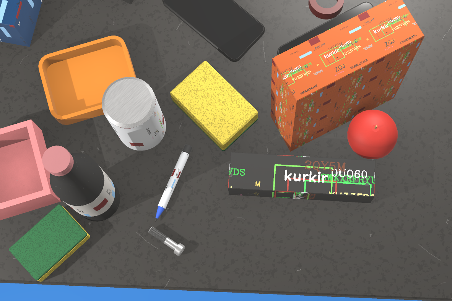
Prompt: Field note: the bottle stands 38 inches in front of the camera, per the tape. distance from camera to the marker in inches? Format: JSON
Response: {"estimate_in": 44.4}

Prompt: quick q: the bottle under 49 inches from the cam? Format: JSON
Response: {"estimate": true}

